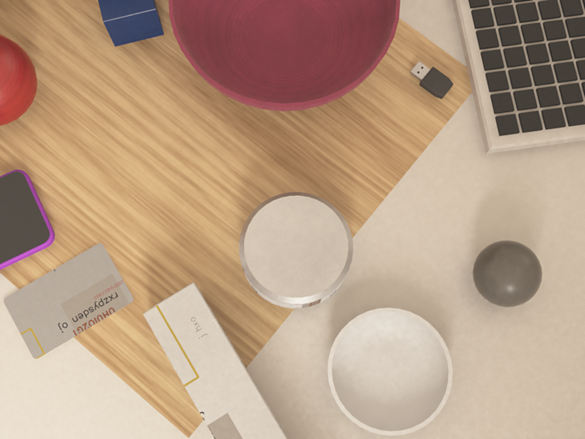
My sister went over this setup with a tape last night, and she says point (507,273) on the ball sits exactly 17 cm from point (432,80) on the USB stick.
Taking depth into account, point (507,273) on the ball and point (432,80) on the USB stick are 17 cm apart.
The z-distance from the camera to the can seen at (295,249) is 52 cm.
